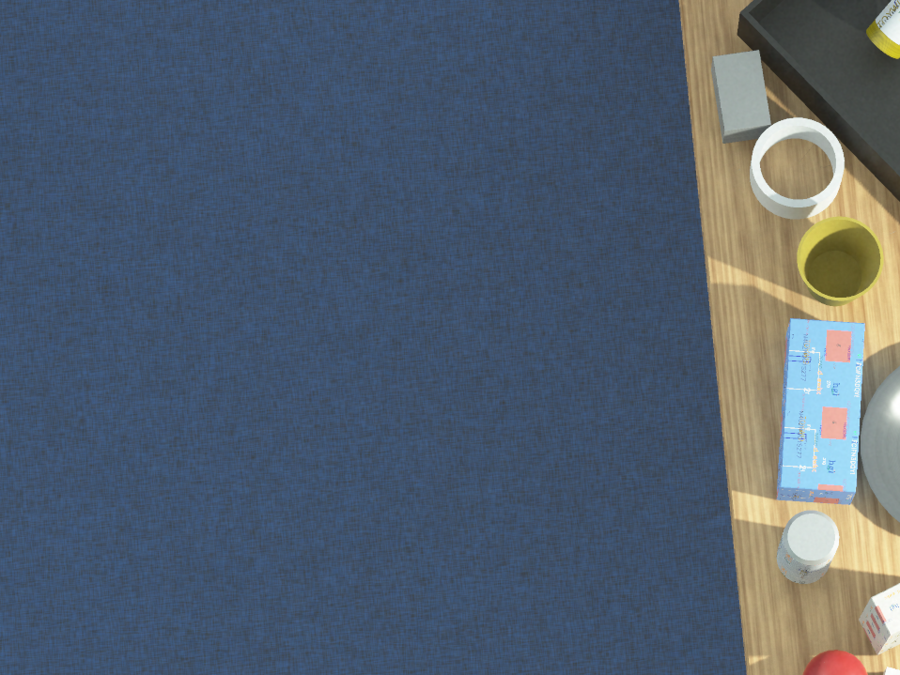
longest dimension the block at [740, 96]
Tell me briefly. around 0.09 m
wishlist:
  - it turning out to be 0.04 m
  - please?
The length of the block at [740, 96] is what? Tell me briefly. 0.09 m, roughly.
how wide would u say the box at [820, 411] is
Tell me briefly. Looks like 0.08 m.
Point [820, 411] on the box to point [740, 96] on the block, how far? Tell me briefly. Roughly 0.33 m.
